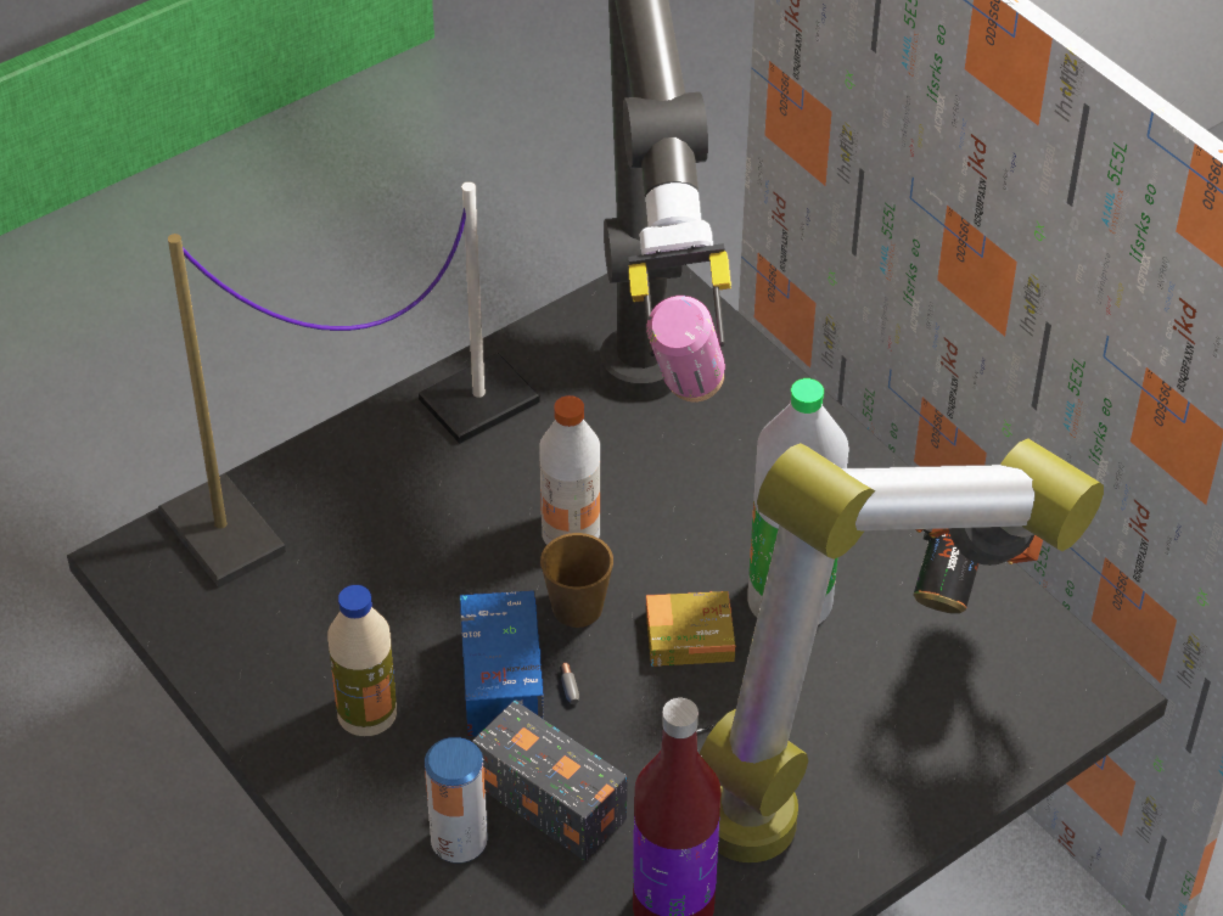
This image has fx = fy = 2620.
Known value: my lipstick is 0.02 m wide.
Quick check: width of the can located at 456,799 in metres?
About 0.05 m across.
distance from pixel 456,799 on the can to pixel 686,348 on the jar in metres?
It's about 0.46 m.
